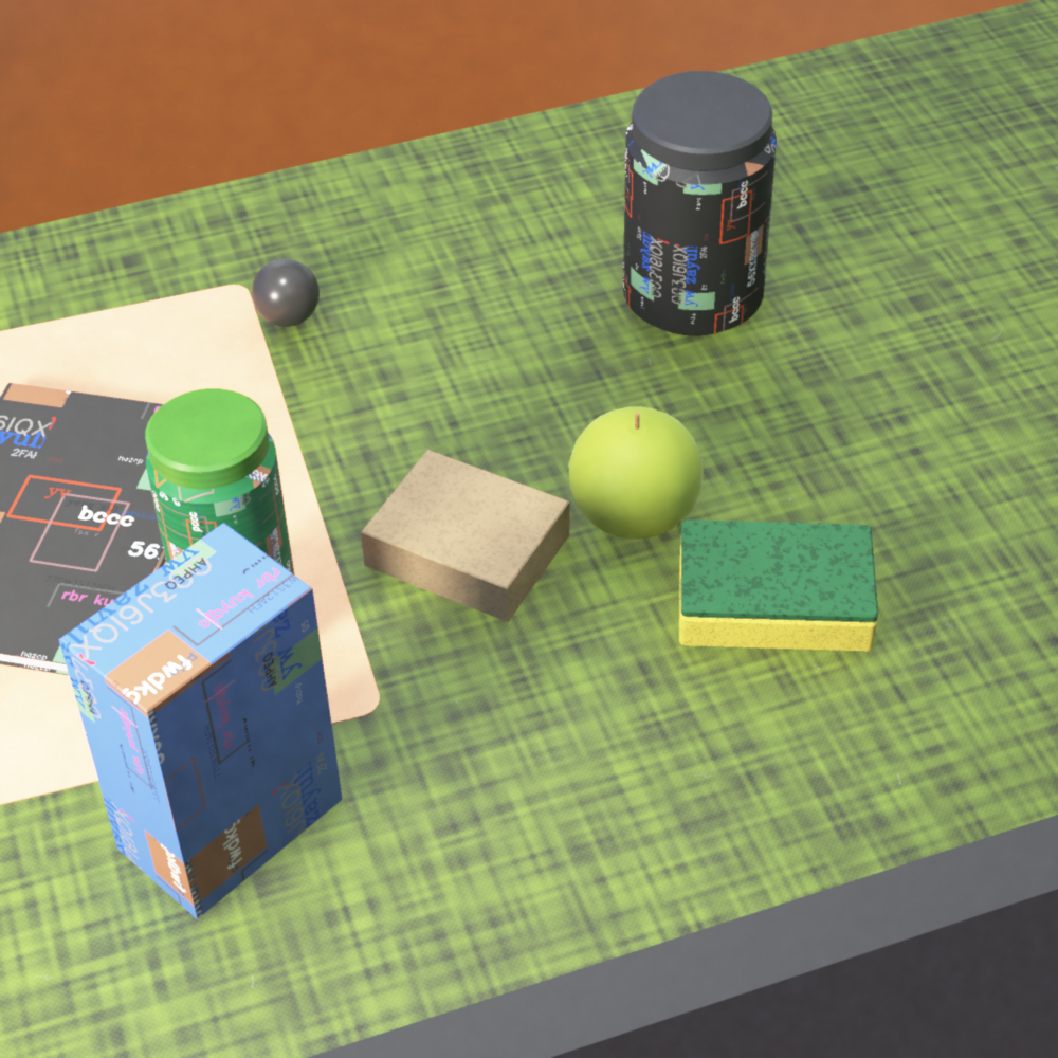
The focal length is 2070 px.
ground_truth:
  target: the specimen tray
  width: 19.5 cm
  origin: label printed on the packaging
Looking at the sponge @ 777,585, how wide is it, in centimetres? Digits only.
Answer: 6.7
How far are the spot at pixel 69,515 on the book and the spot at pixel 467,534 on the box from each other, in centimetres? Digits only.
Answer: 21.8
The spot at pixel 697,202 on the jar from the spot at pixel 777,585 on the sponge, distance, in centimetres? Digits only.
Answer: 23.2
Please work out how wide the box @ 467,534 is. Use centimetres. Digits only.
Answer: 9.2
